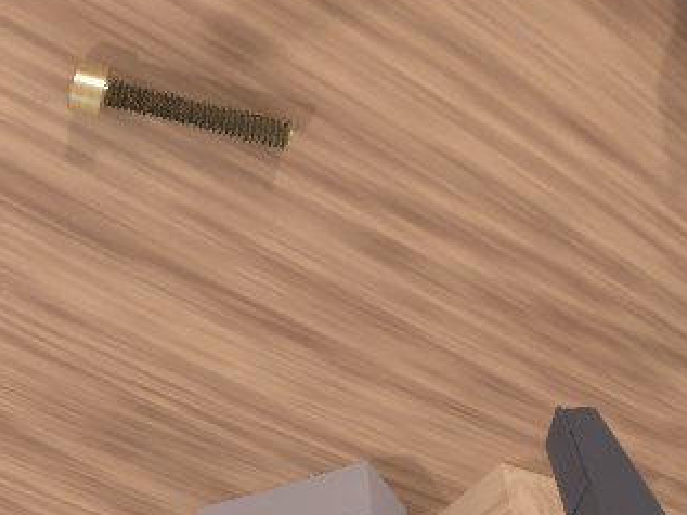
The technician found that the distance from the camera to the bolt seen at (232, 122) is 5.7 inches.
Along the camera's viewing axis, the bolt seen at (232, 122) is 5.7 inches out.
